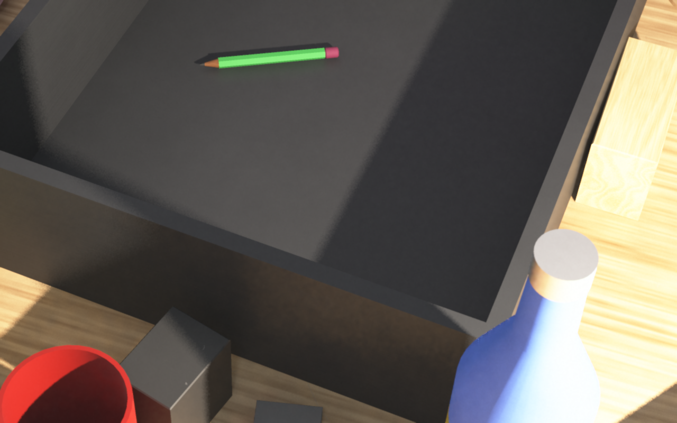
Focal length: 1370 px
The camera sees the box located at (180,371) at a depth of 33.5in.
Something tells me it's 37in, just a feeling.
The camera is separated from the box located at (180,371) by 33.5in.
